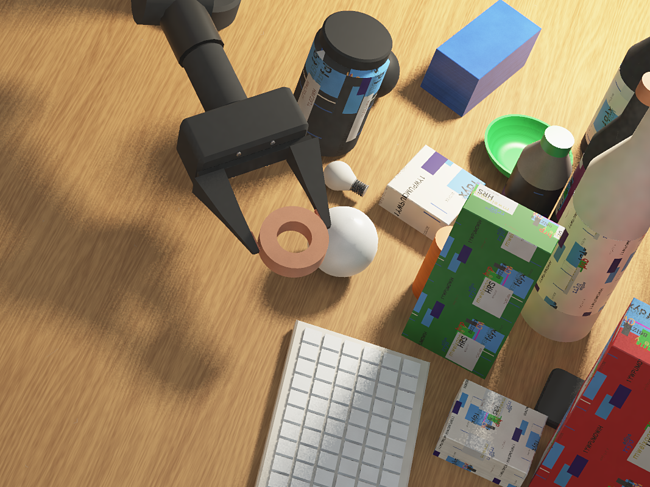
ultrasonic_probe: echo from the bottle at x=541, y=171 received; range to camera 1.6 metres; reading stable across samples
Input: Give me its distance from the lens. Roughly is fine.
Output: 1.6 metres
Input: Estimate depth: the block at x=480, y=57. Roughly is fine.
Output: 1.7 metres
